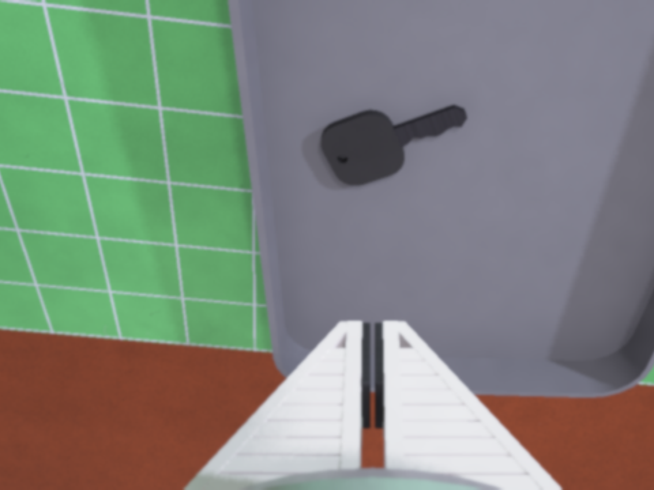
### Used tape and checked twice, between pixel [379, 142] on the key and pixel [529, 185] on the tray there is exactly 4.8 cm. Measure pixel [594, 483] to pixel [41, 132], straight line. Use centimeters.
153.2 cm.

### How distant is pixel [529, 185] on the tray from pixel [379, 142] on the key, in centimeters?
4.8 cm.

